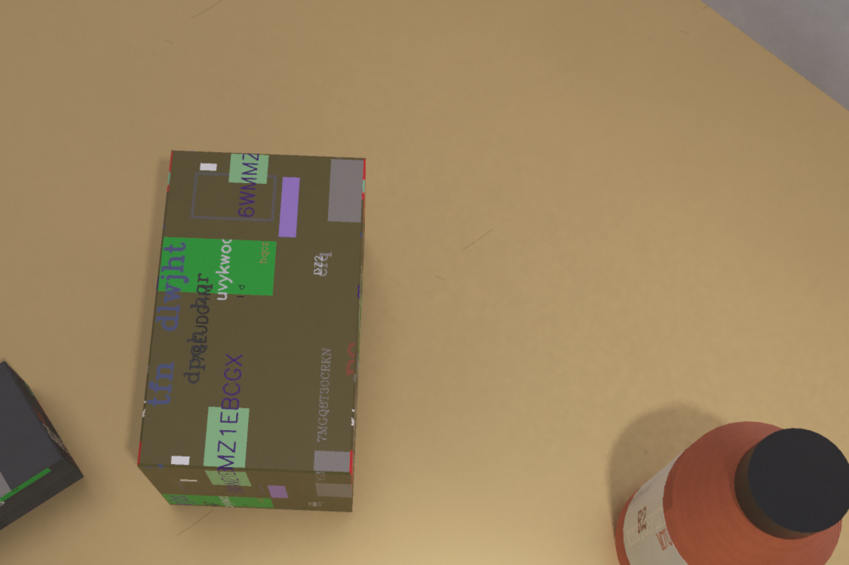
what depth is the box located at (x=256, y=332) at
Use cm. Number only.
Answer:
40.2
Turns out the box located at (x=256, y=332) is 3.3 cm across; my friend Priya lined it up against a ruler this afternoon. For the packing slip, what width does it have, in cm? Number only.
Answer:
3.3
